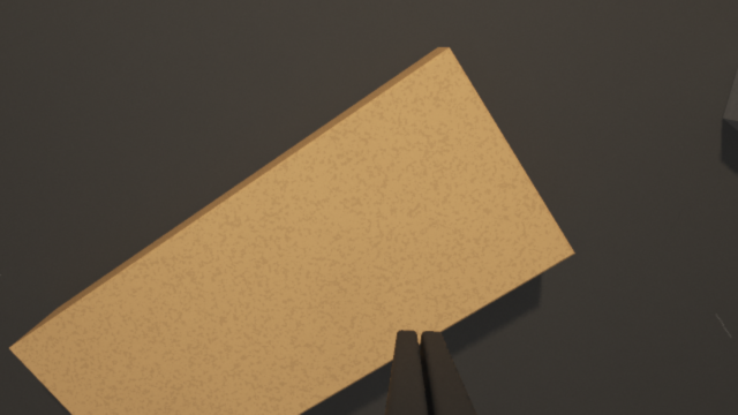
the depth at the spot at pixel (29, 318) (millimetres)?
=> 192
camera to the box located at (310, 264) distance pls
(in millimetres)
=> 156
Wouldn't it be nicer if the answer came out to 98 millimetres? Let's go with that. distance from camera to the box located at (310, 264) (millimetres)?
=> 156
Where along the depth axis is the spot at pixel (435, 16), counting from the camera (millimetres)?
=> 163
